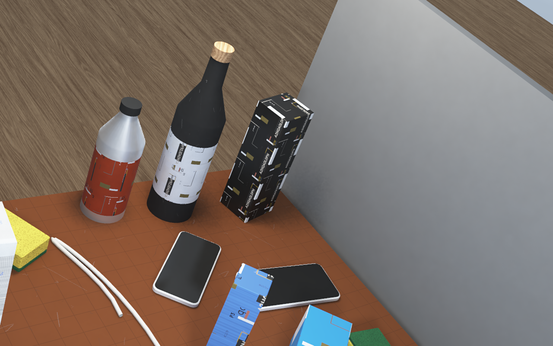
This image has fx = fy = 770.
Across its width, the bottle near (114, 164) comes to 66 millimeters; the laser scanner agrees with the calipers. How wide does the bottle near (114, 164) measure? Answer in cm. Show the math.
Actual size ≈ 6.6 cm (from the question)
No estimate is needed, so the answer is 6.6 cm.
